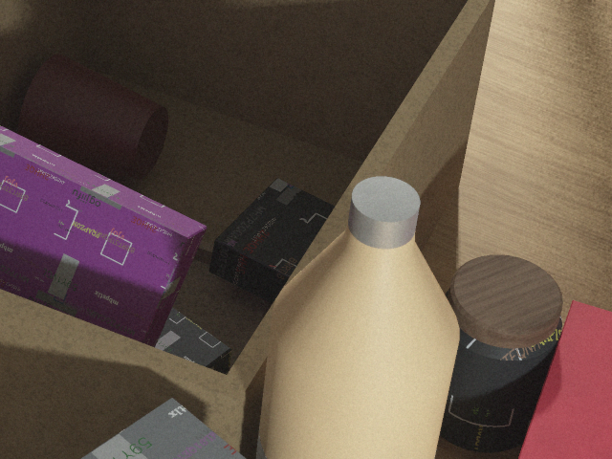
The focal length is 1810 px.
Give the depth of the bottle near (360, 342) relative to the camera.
0.804 m.
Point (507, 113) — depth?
1.346 m.
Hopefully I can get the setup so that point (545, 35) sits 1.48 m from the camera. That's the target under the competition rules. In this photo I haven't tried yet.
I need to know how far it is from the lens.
1.423 m.
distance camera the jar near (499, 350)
1.037 m.
